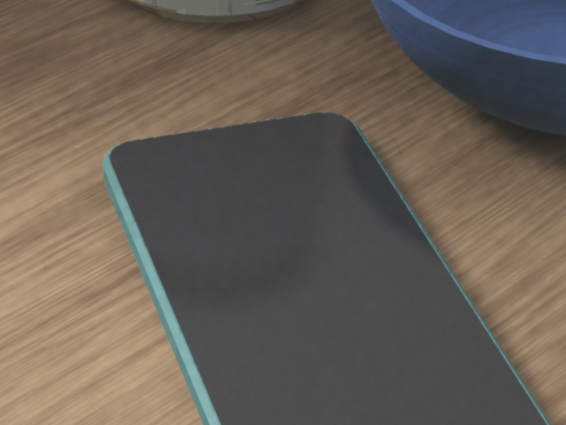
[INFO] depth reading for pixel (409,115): 519 mm
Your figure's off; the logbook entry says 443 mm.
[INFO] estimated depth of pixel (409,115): 443 mm
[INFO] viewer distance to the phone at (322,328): 360 mm
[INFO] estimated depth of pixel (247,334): 358 mm
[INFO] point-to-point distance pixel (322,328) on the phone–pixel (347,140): 73 mm
